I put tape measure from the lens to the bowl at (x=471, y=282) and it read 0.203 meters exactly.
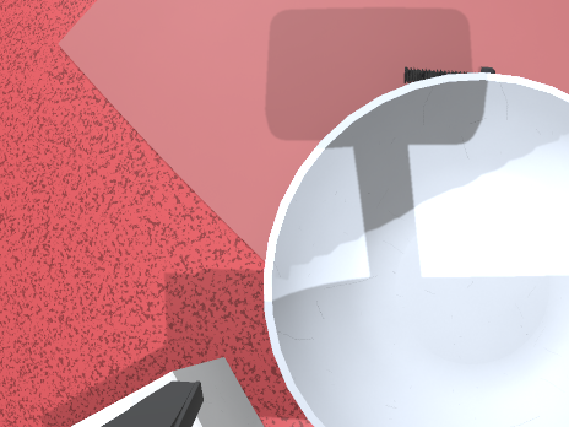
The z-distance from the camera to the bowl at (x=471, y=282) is 0.203 meters.
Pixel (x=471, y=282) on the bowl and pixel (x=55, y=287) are 0.199 meters apart.
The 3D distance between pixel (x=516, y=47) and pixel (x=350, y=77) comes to 0.079 meters.
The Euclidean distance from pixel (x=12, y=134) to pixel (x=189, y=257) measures 0.135 meters.
